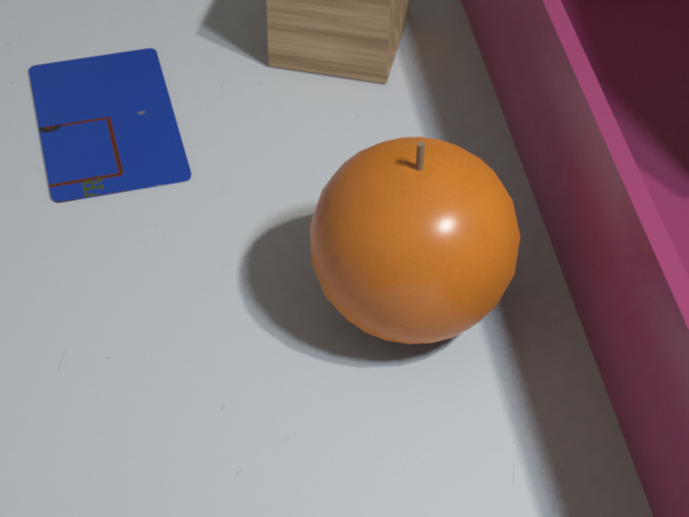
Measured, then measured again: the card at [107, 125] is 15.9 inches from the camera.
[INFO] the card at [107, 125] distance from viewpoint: 15.9 inches.
